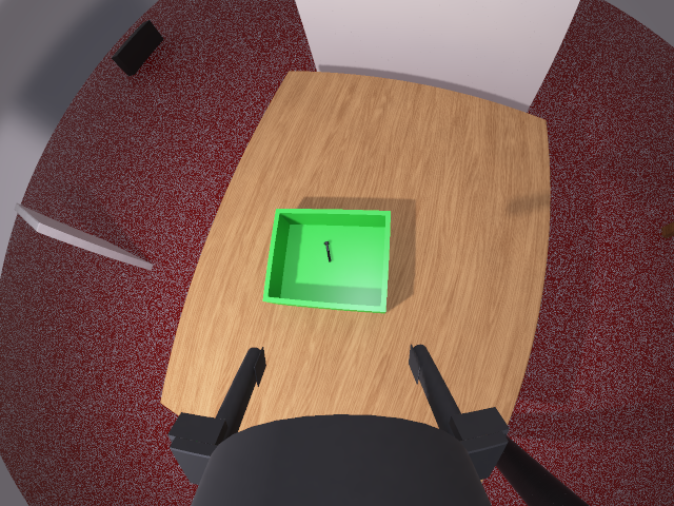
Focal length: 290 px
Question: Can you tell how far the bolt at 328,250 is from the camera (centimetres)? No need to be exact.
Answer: ~40 centimeters

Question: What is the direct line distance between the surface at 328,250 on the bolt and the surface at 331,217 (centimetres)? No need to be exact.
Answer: ~5 centimeters

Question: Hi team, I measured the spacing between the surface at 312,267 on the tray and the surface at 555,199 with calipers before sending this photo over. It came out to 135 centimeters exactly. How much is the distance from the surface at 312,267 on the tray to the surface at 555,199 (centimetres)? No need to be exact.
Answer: 135 centimeters

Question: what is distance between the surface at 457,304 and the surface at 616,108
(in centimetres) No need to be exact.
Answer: ~230 centimeters

